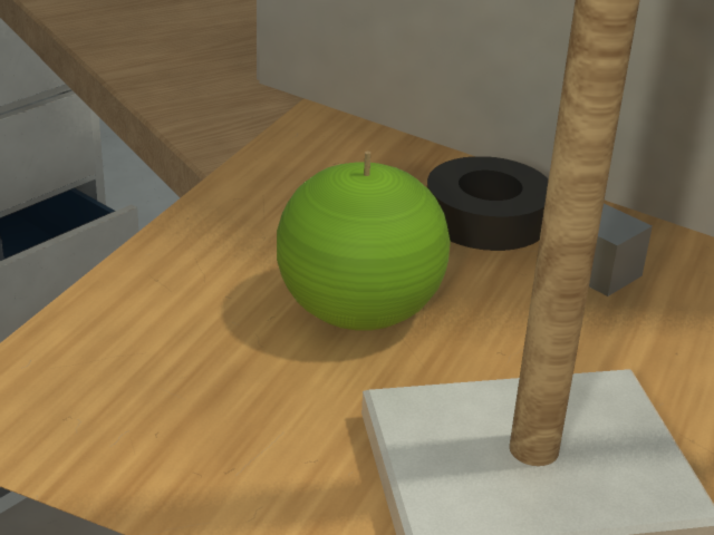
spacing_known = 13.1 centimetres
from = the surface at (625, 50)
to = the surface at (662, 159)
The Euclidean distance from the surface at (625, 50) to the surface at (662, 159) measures 13.1 centimetres.
